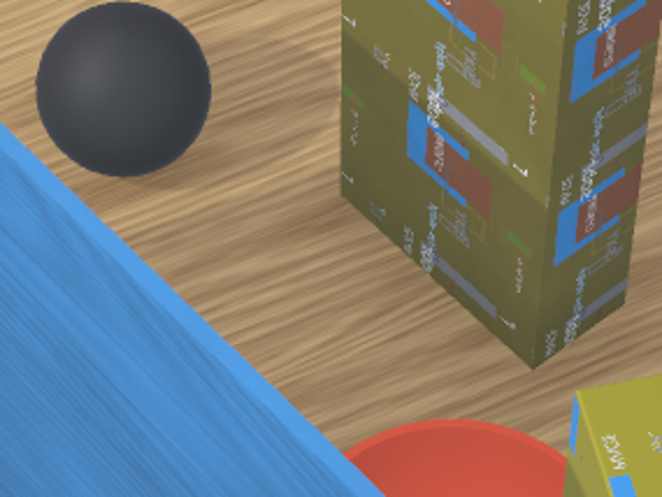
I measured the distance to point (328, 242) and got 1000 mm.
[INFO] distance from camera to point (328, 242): 1000 mm
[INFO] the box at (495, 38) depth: 877 mm
